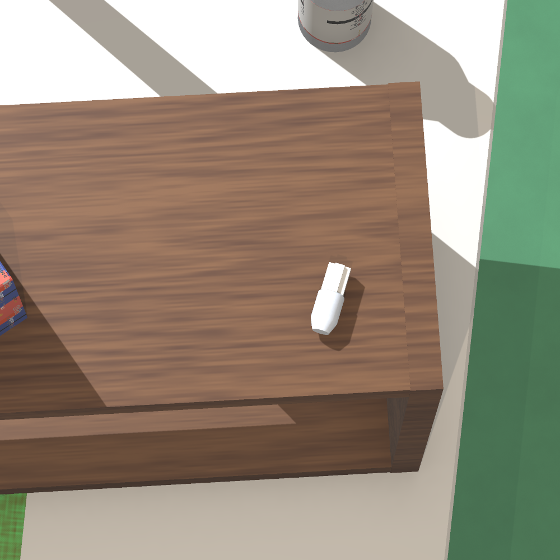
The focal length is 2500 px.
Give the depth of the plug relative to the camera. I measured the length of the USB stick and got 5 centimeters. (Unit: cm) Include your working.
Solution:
Real size: about 3.7 cm
Edges: (320, 333), (340, 264)
Apparent size = sqrt((340 - 320)^2 + (333 - 264)^2) = 72 px
Depth = focal length * real size / apparent size = 2500 * 3.7 / 72 = 128.5 cm
